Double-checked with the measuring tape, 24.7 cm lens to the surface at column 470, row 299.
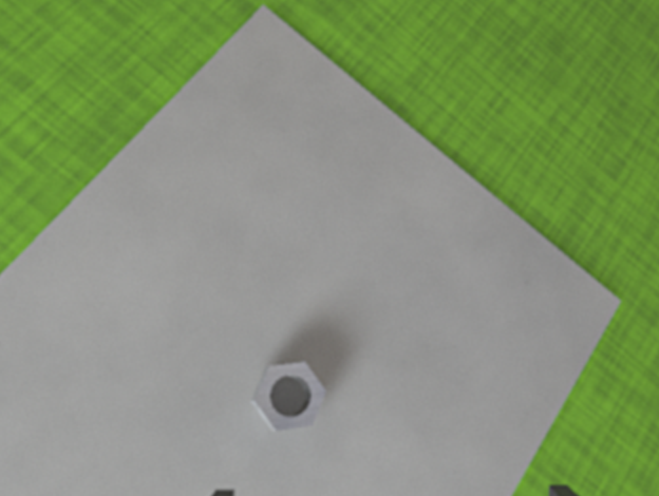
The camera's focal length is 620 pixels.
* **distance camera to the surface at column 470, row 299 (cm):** 24.7
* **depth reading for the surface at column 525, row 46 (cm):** 28.5
